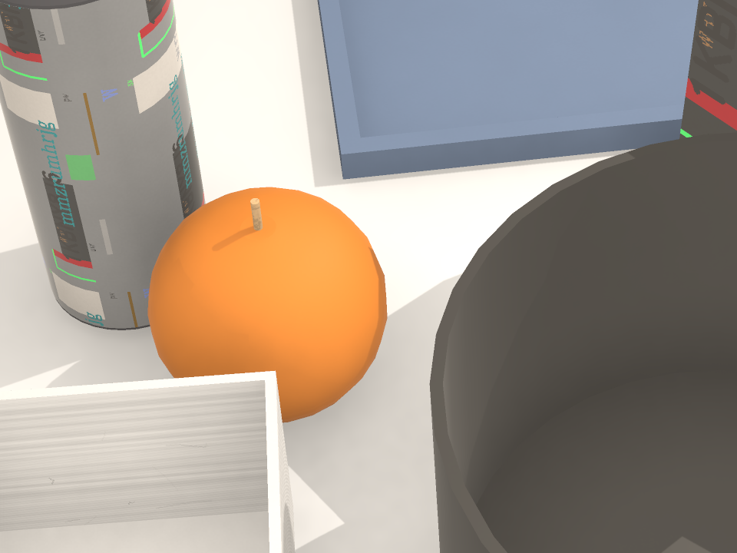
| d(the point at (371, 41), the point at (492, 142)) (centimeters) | 7.7 |
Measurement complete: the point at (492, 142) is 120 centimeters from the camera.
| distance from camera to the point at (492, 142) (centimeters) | 120 |
